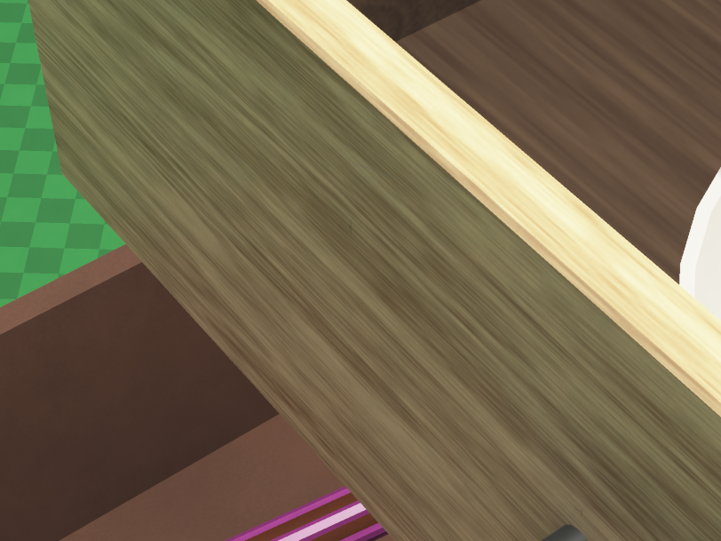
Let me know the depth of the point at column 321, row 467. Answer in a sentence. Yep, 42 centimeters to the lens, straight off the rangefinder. The point at column 321, row 467 is at a depth of 42 centimeters.
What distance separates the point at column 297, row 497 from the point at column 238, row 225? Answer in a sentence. The segment joining the point at column 297, row 497 and the point at column 238, row 225 has a length of 14.8 centimeters.
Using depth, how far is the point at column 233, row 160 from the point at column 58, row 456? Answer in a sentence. The 3D distance between the point at column 233, row 160 and the point at column 58, row 456 comes to 14 centimeters.
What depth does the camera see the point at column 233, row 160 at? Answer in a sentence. The distance between the lens and the point at column 233, row 160 is 26.9 centimeters.
